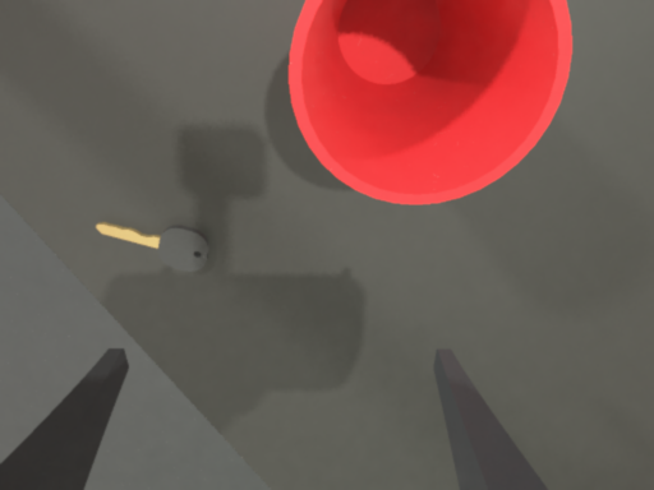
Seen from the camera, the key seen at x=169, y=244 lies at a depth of 25.1 cm.
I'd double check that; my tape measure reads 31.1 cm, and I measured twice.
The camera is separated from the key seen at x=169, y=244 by 31.1 cm.
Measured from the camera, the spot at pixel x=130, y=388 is 198.7 cm away.
